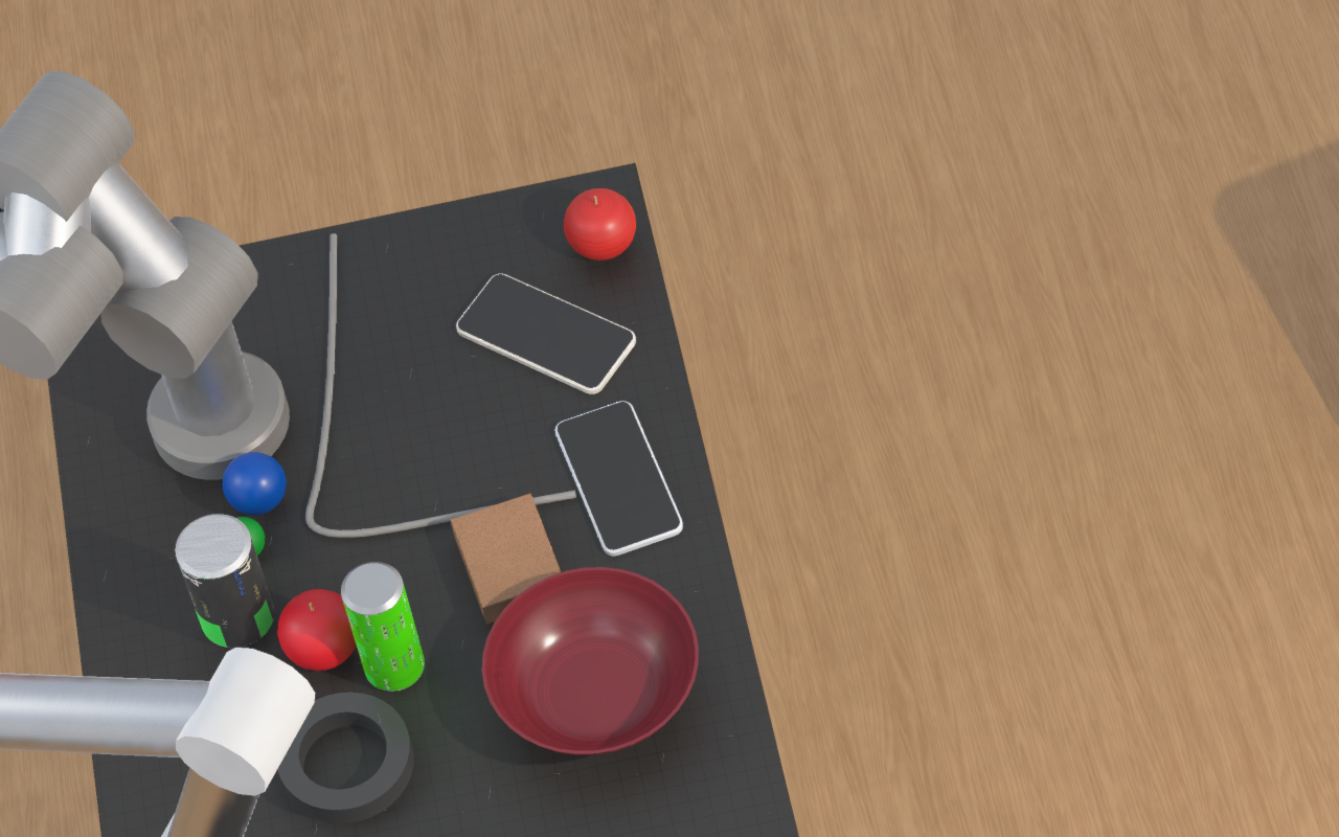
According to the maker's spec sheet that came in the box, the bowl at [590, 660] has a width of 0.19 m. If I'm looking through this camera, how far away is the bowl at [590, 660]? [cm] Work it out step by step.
Physical span = 19.0 cm, as given
Edges: (482, 661), (698, 661)
Span in the image = 698 - 482 = 216 px
Focal length ≈ 3750 px
Distance from the camera = focal length · physical span / span in the image = 3750 · 19.0 / 216 = 329.9 cm
